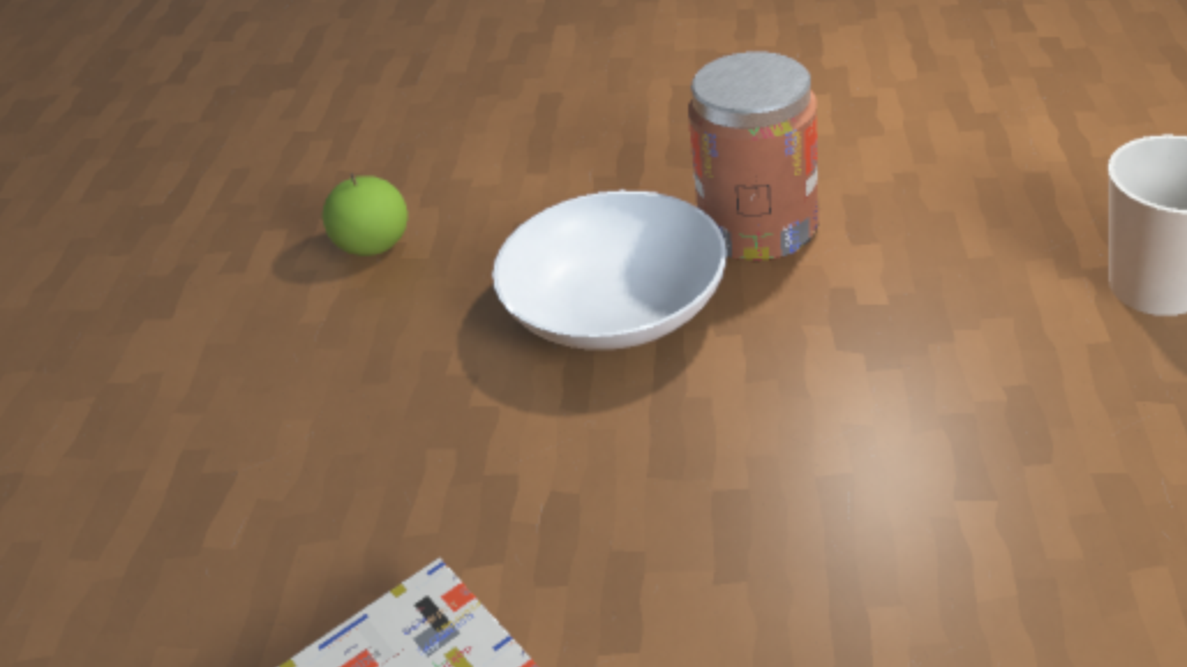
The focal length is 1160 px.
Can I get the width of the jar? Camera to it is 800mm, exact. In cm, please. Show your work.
Distance from the camera ≈ 80.0 cm (as stated)
Edges: (693, 156), (816, 156)
Size in pixels = 816 - 693 = 123 px
True size = distance from the camera × size in pixels / focal length = 80.0 × 123 / 1160 = 8.5 cm
